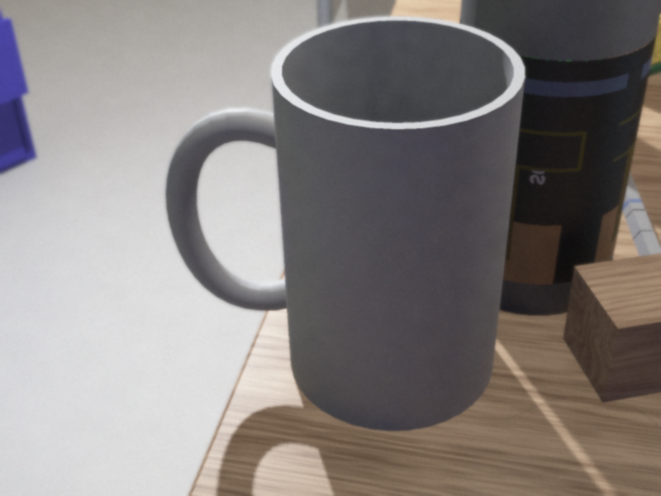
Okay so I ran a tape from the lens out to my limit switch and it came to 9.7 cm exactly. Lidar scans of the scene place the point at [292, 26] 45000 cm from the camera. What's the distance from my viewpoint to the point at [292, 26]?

About 241.6 cm, going by the photo. Is 45000 cm a typo?

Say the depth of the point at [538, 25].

About 28.1 cm.

